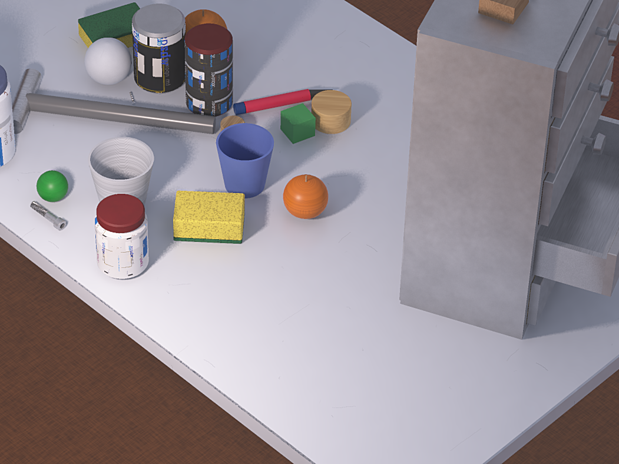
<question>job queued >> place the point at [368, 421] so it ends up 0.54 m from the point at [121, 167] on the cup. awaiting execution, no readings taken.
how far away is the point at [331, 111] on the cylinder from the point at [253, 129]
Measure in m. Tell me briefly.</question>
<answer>It comes to 0.14 m.</answer>
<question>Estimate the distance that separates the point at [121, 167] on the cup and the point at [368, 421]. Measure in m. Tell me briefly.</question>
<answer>~0.53 m</answer>
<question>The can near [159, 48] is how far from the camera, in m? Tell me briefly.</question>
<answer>About 3.41 m.</answer>
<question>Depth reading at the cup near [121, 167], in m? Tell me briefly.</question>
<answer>I'd estimate 3.31 m.</answer>
